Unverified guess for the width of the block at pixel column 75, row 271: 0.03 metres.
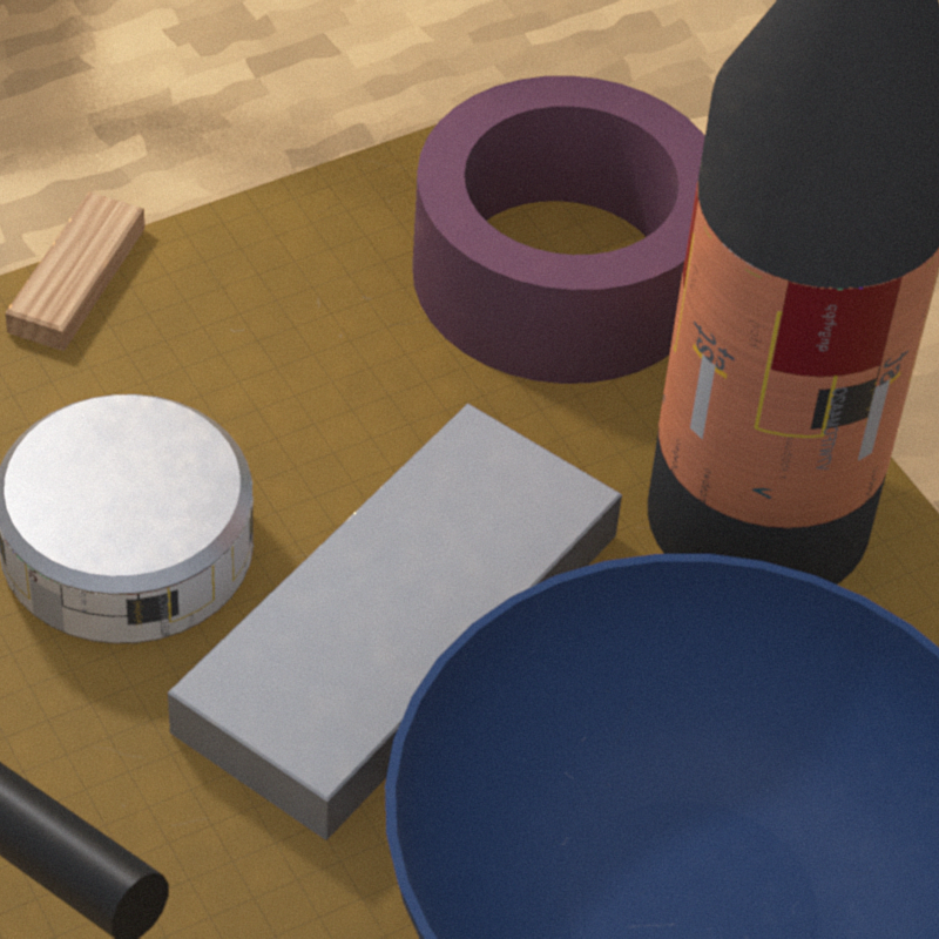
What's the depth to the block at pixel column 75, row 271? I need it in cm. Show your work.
Real size ≈ 2.5 cm
Endpoints: (47, 252), (104, 289)
Apparent size = √((104 − 47)² + (289 − 252)²) = 68 px
Focal length ≈ 2780 px
Distance = focal length × real size / apparent size = 2780 × 2.5 / 68 = 102.2 cm
